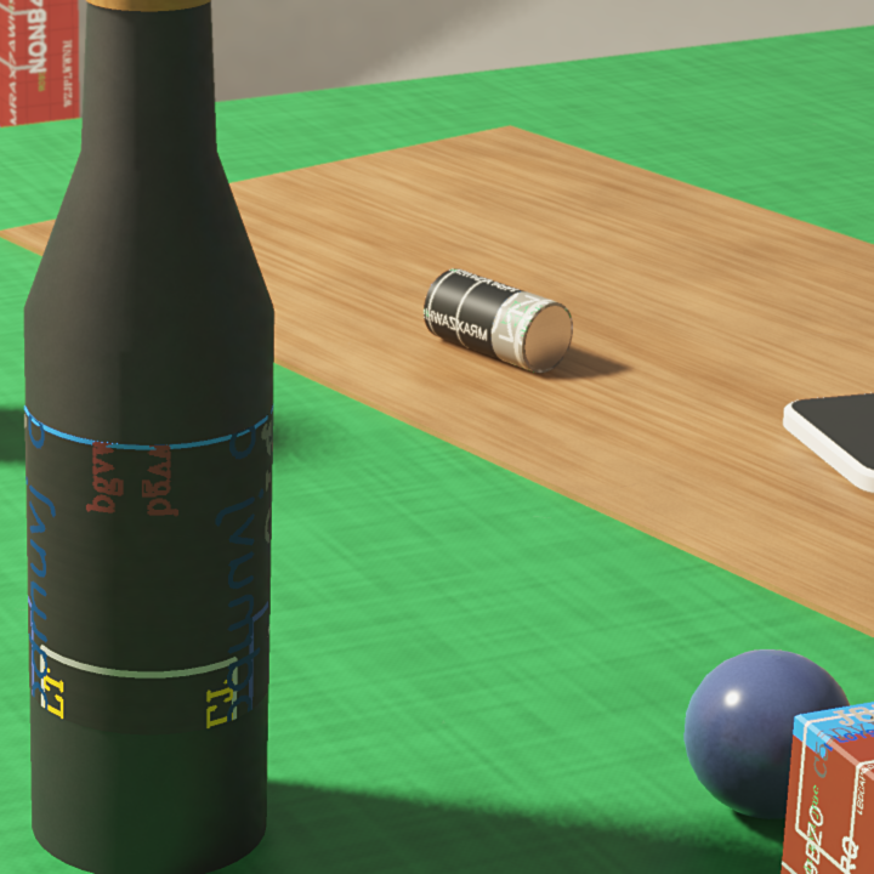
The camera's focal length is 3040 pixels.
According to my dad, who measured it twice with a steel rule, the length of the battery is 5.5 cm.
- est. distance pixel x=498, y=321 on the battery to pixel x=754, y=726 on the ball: 34 cm
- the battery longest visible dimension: 5.5 cm
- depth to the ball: 75.1 cm
